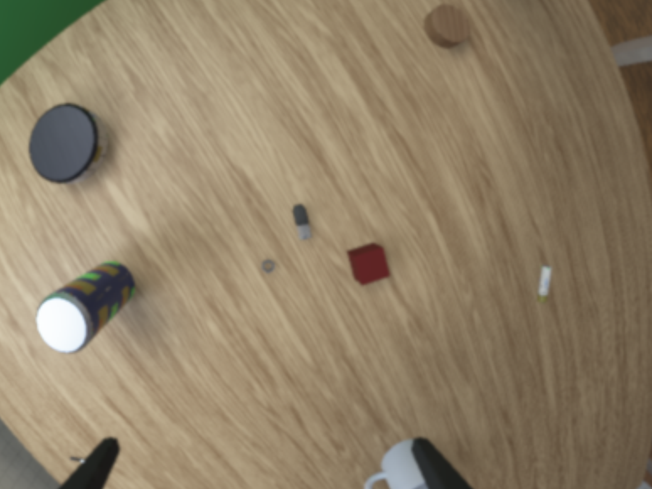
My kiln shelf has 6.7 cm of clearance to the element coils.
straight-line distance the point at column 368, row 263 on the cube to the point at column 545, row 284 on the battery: 27.4 cm
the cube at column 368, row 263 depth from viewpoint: 38.8 cm
